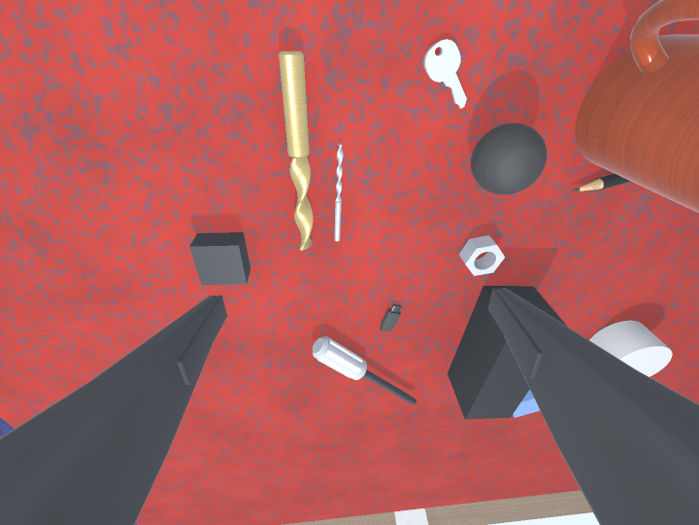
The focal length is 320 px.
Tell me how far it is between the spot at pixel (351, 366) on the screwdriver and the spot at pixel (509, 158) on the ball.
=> 20.6 cm.
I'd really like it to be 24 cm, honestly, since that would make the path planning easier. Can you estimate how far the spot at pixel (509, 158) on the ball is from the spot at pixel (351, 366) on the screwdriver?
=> 20.6 cm.
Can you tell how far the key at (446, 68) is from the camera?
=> 17.2 cm.
